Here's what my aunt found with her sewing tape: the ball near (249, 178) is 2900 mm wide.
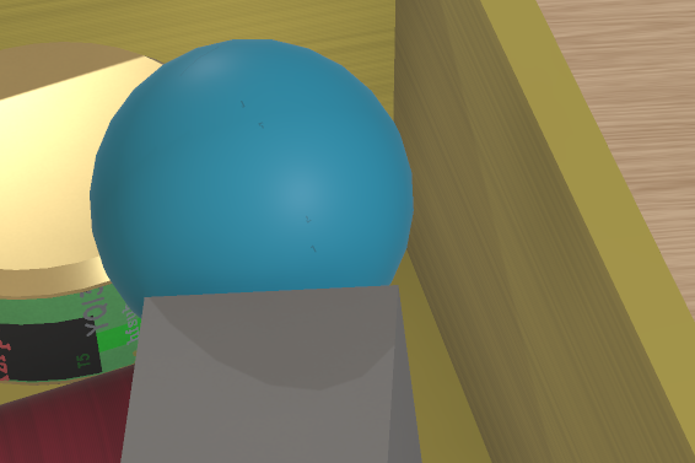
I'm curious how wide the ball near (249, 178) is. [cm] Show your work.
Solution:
2900 mm can't be right, so I'll go by the picture.
Depth ≈ 64.1 cm
Edges: (90, 191), (405, 150)
Apparent size = √((405 − 90)² + (191 − 150)²) = 318 px
Focal length ≈ 3160 px
Actual size = depth × apparent size ÷ focal length = 64.1 × 318 ÷ 3160 = 6.5 cm
